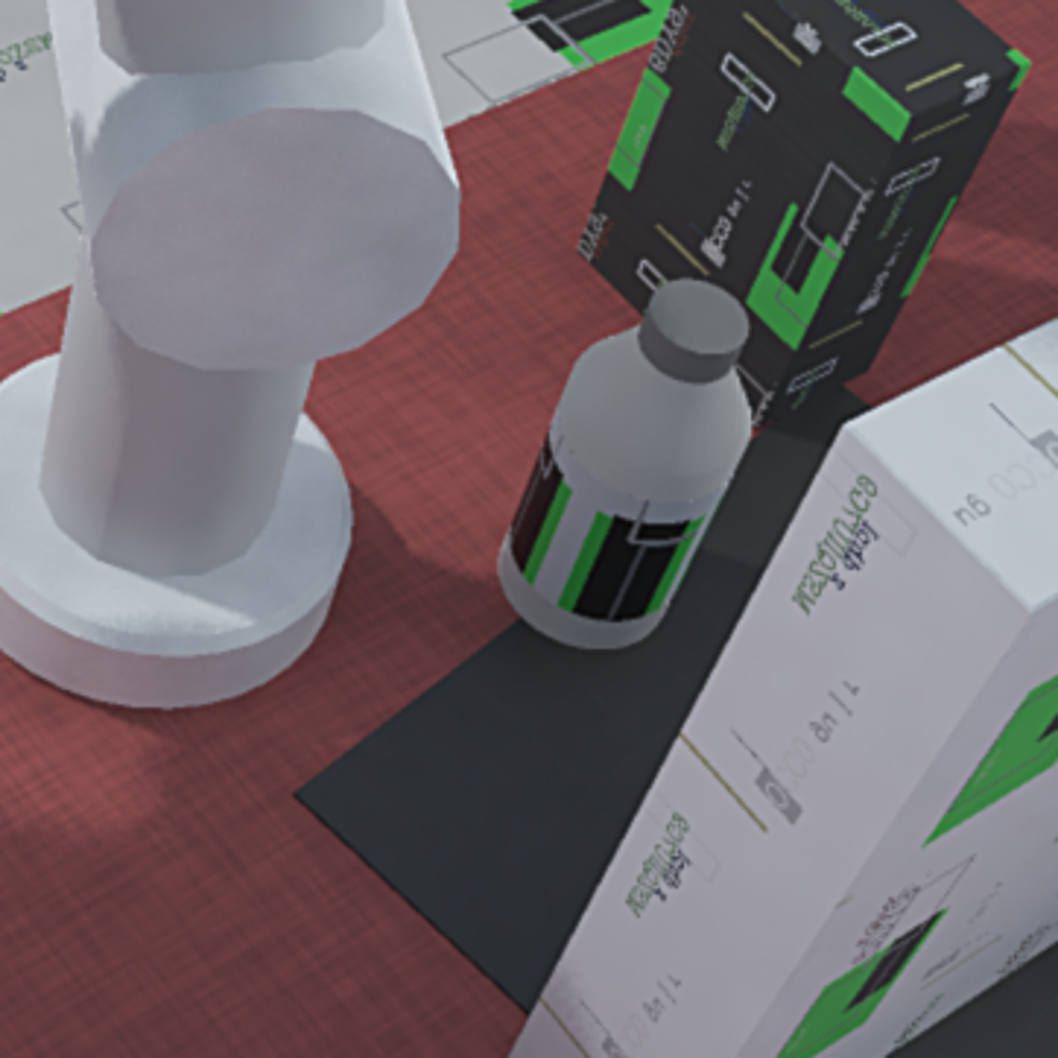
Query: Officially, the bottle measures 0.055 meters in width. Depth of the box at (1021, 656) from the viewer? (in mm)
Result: The camera is 520 mm from the box at (1021, 656).
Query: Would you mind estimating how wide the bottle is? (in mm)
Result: You said it's 55 mm.
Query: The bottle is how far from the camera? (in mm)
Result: 782 mm from the camera.
